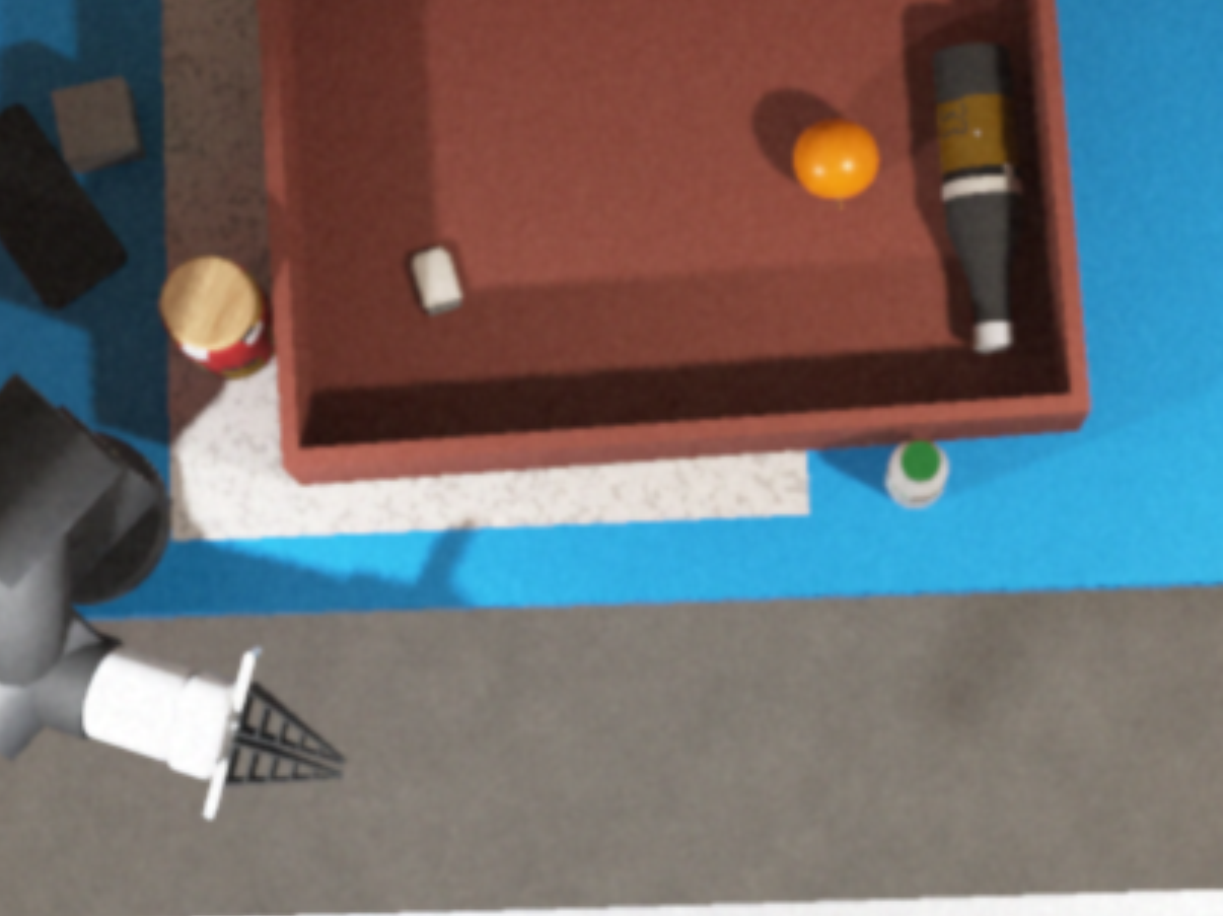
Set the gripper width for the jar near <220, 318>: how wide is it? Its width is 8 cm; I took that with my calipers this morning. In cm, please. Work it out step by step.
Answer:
Real size = 8.0 cm (given)
Answer: 8.0 cm
